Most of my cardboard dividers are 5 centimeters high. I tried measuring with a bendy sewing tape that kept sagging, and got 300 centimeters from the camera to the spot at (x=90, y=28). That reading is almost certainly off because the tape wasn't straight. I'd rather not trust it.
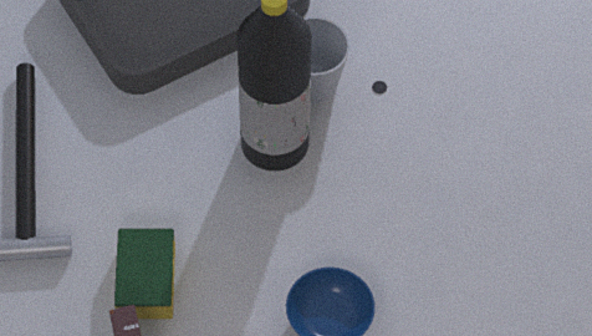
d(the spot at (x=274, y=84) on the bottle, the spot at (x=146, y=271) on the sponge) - 28 centimeters
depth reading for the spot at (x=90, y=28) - 230 centimeters
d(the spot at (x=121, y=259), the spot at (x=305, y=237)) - 23 centimeters
